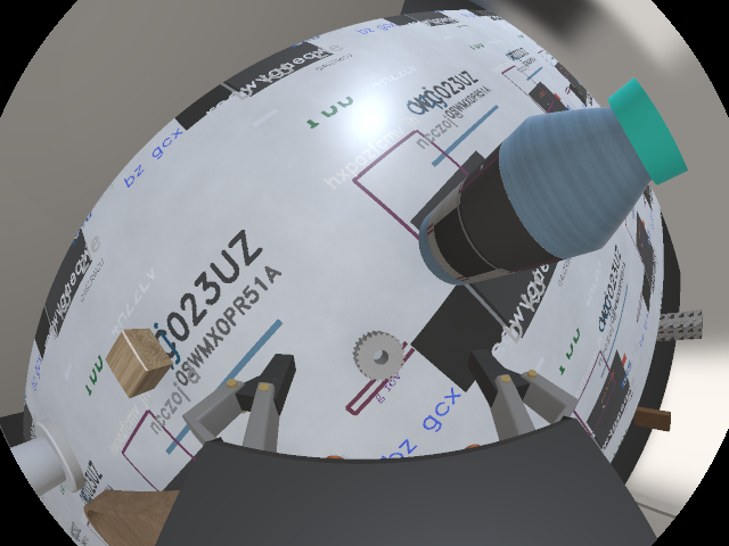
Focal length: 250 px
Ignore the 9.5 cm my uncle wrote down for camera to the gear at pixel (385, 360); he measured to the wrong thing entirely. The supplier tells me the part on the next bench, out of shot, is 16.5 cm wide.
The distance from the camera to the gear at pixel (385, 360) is 12.8 cm.
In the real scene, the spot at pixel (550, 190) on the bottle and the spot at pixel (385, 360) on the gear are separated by 11.1 cm, point to point.
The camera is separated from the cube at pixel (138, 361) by 8.8 cm.
